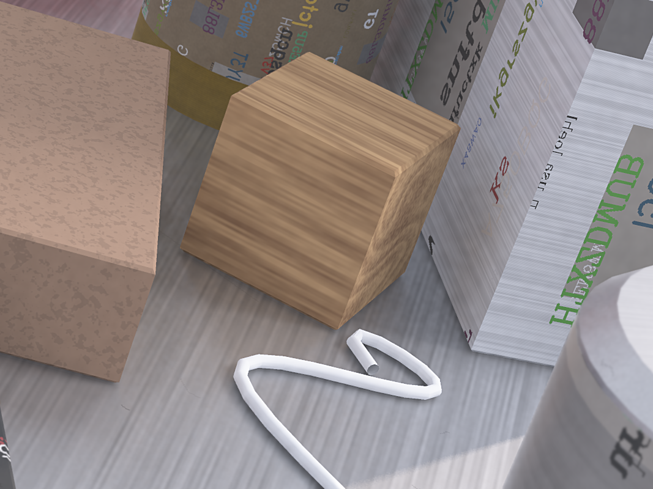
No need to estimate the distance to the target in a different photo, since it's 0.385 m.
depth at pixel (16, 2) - 0.659 m
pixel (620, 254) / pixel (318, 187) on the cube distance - 0.074 m
